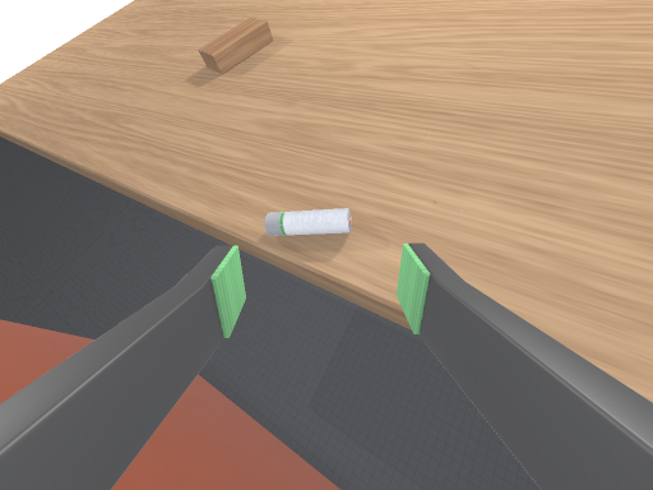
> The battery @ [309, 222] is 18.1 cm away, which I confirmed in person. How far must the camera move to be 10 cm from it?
That would be 8.1 cm.
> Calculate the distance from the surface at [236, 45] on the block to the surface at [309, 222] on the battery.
Measured in 3D, the distance from the surface at [236, 45] on the block to the surface at [309, 222] on the battery is 32.2 cm.
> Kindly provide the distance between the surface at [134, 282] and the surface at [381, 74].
Between the surface at [134, 282] and the surface at [381, 74], the distance is 177.5 cm.
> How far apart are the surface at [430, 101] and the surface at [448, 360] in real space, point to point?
As the crow flies, the surface at [430, 101] to the surface at [448, 360] is 23.8 cm.
